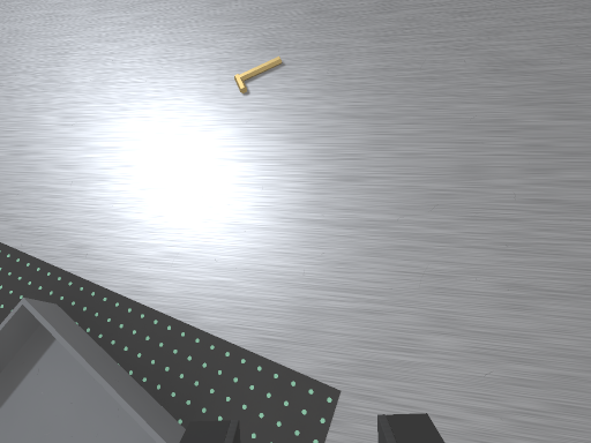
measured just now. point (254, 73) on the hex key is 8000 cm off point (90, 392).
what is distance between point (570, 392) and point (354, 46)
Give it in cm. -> 26.9 cm
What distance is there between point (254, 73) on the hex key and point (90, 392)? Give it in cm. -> Roughly 25.7 cm. The 8000 cm figure must have the wrong number or unit.
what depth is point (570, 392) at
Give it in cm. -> 18.1 cm
